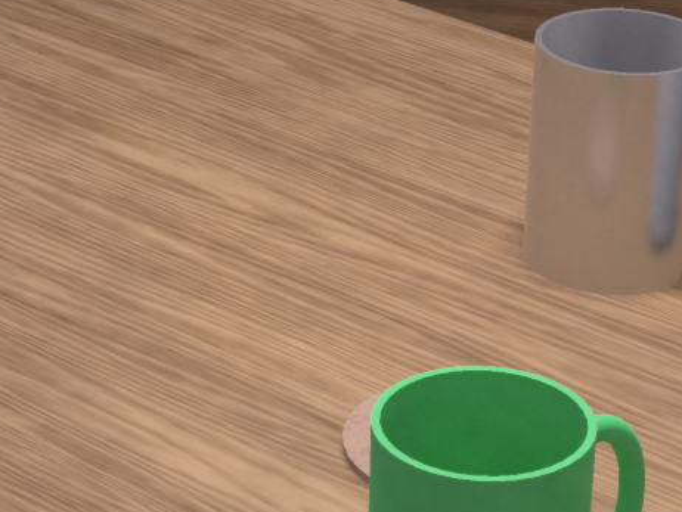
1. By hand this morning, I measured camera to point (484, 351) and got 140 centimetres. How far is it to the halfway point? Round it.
70 centimetres
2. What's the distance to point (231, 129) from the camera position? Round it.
around 167 centimetres
